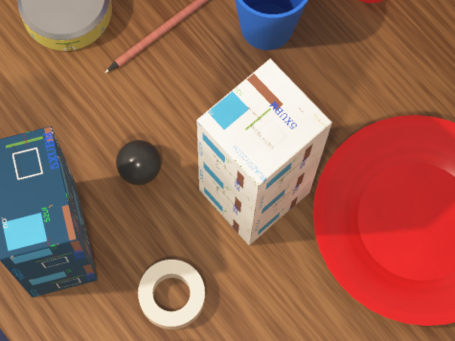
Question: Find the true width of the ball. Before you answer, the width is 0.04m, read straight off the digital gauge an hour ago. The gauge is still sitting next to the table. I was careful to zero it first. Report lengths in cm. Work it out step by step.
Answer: True span = 4.0 cm (from the question)
No estimate is needed, so the answer is 4.0 cm.
